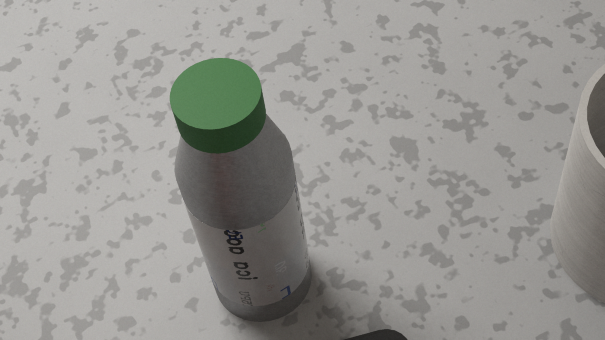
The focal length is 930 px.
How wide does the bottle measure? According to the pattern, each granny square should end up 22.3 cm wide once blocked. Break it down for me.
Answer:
Depth ≈ 33.2 cm
Endpoints: (185, 208), (295, 171)
Apparent size = √((295 − 185)² + (208 − 171)²) = 116 px
True size = depth × apparent size ÷ focal length = 33.2 × 116 ÷ 930 = 4.1 cm
